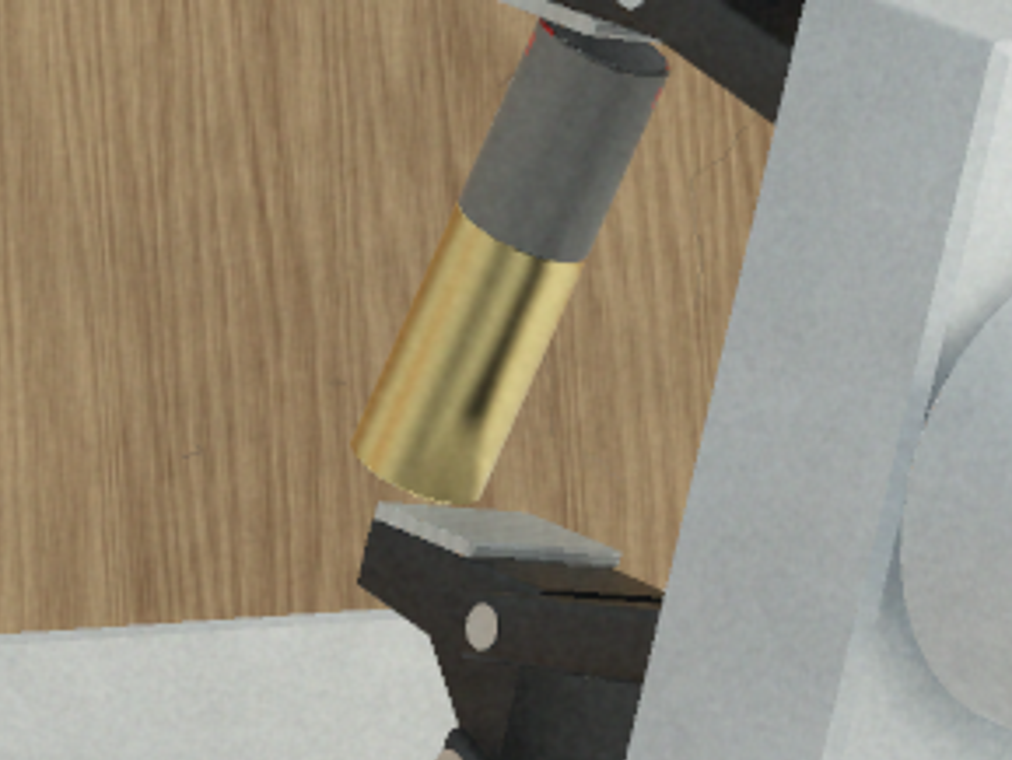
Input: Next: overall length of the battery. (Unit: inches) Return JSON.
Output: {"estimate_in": 2}
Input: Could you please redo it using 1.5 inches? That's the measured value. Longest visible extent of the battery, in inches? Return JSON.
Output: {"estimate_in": 1.5}
